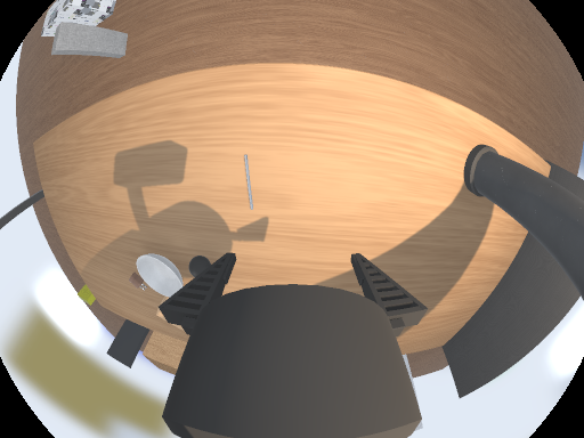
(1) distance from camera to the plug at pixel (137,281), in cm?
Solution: The camera is 38.9cm from the plug at pixel (137,281).
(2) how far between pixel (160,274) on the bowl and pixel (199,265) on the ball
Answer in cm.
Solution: Straight line: 16.4cm.
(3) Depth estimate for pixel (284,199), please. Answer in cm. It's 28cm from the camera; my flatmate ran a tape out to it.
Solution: The depth is 28cm.
